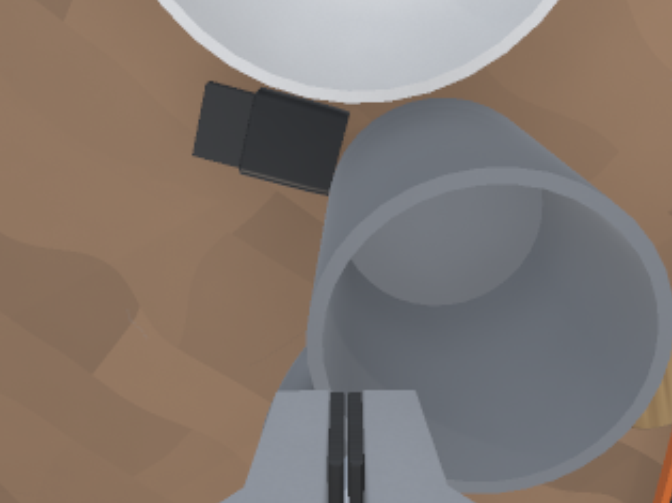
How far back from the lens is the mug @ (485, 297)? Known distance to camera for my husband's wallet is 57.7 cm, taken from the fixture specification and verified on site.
20.7 cm or so.
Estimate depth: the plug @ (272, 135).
18.7 cm, roughly.
